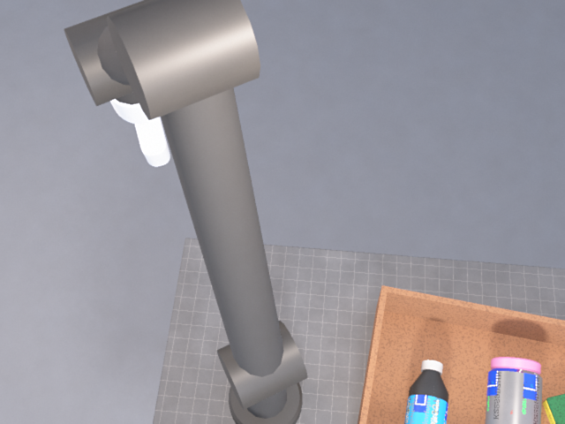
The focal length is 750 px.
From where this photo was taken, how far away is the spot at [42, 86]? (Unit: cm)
Estimated at 216.3 cm.
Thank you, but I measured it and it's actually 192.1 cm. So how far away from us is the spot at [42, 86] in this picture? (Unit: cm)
That's given as 192.1 cm.
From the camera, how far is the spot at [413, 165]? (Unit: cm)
That's 179.4 cm.
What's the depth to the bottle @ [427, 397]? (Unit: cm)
Depth: 91.9 cm.
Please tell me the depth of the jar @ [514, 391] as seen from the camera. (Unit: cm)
89.3 cm.
